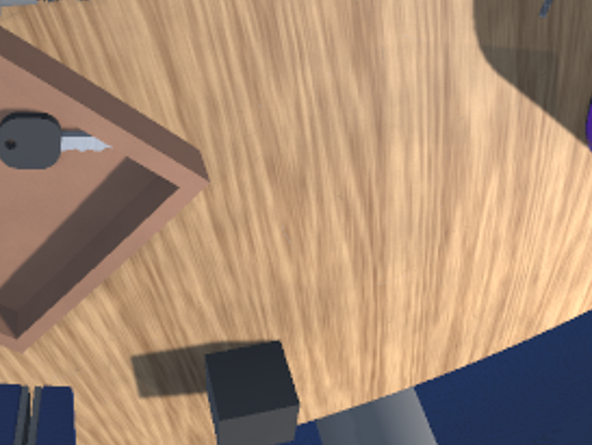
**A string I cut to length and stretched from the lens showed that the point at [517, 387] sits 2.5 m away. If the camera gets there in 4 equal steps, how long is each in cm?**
62.5 cm

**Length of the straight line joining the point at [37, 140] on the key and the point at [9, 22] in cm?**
3.9 cm

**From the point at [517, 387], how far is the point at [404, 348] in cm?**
237.7 cm

